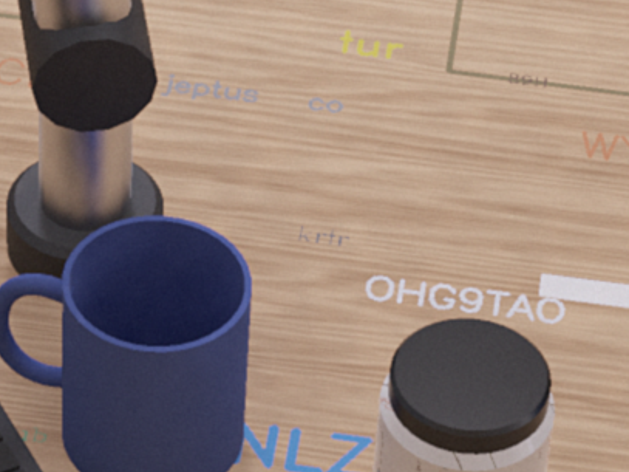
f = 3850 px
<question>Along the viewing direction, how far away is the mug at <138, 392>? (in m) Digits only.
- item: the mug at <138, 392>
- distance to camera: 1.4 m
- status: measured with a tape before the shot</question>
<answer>1.4</answer>
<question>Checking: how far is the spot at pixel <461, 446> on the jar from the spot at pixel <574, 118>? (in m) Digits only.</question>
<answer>0.3</answer>
